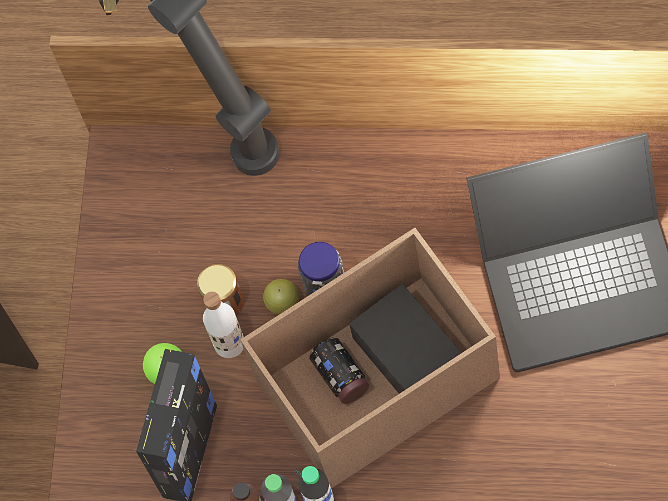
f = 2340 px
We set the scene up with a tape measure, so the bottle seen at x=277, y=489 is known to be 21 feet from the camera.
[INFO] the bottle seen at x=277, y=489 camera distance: 21 feet
